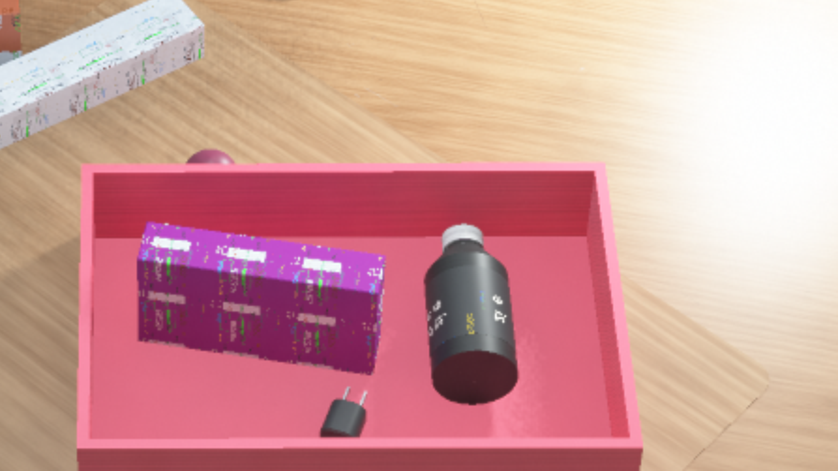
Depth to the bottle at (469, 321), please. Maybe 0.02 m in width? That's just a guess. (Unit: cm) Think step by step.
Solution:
True size: about 5.8 cm
Edges: (428, 318), (510, 311)
Size in the image = sqrt((510 - 428)^2 + (318 - 311)^2) = 82 px
Focal length: about 3300 px
Distance = focal length * true size / size in the image = 3300 * 5.8 / 82 = 233.4 cm
